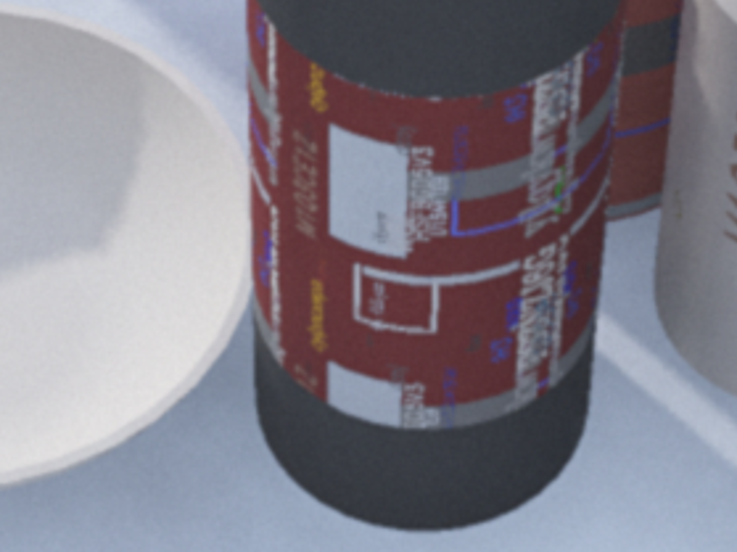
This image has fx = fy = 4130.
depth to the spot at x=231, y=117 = 985 mm
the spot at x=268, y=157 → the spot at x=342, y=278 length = 30 mm
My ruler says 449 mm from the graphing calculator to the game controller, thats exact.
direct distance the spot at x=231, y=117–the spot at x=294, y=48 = 185 mm
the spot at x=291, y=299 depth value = 868 mm
